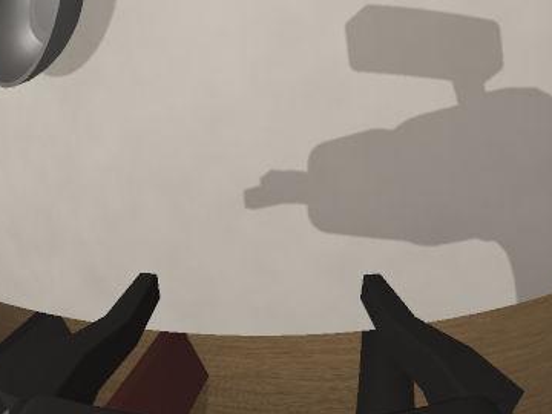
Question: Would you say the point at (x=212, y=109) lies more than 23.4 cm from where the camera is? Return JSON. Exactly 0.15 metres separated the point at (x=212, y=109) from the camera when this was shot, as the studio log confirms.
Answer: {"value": false}

